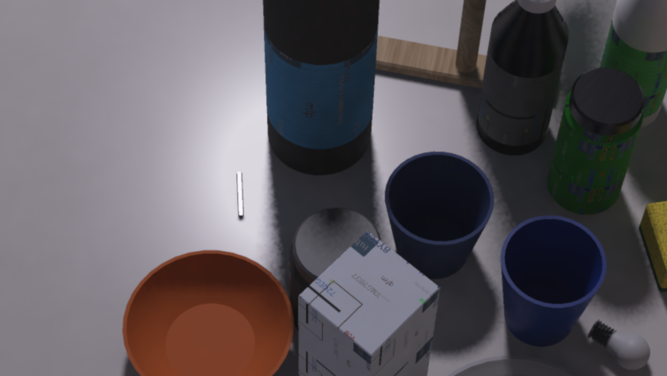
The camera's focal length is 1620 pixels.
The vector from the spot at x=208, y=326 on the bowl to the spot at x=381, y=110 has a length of 0.25 meters.
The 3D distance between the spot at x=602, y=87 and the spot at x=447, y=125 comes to 0.18 meters.
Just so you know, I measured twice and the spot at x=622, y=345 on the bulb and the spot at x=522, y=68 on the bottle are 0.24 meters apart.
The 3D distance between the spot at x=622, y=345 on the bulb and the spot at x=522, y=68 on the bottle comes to 0.24 meters.
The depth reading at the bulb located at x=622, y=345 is 1.32 meters.
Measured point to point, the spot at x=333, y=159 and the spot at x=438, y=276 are 0.14 meters apart.
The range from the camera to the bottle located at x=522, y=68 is 1.34 meters.
